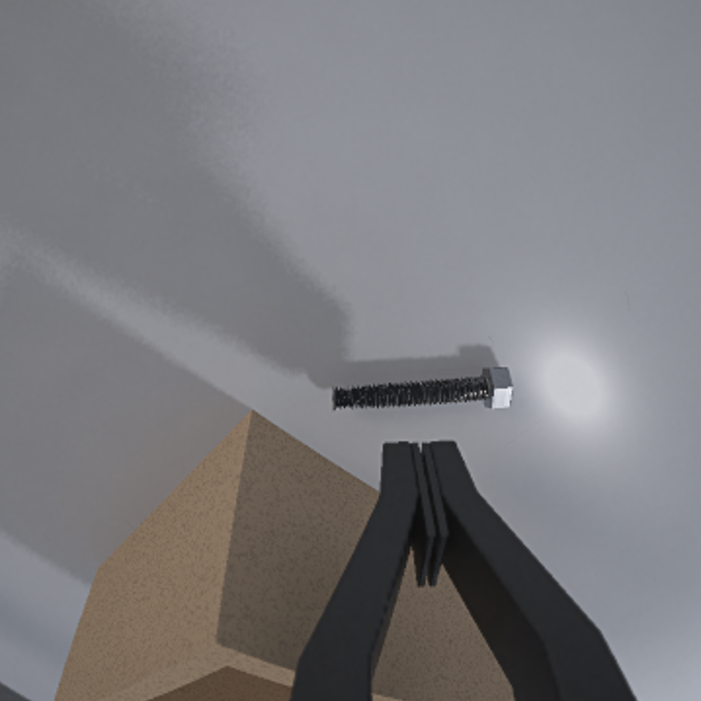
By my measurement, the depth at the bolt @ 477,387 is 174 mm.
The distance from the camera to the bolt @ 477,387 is 174 mm.
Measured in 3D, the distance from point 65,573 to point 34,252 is 199 mm.
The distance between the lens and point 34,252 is 147 mm.
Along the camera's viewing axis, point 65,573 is 235 mm out.
